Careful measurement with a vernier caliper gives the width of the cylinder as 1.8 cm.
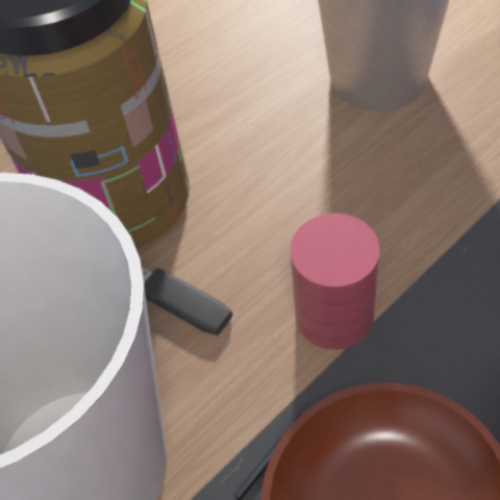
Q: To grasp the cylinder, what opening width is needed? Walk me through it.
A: True span = 1.8 cm (from the question)
So the width is 1.8 cm.
